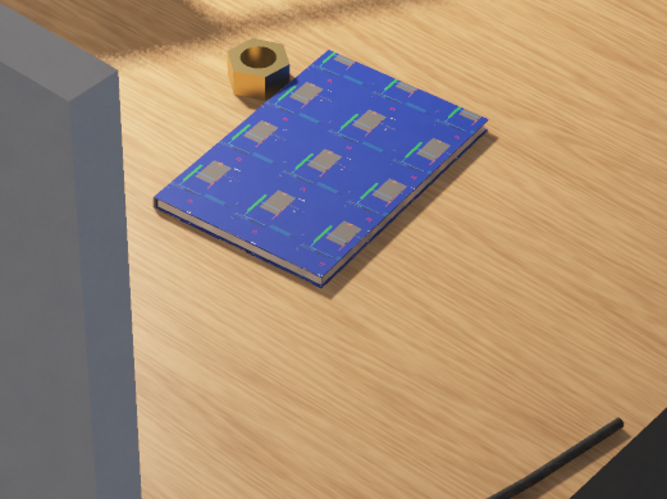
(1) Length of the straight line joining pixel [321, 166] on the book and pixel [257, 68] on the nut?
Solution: 0.12 m.
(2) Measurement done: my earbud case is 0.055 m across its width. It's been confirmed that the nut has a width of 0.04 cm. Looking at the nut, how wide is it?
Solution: I think there's been a mix-up: it looks like 0.04 m, not 0.04 cm.
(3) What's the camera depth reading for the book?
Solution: 1.62 m.
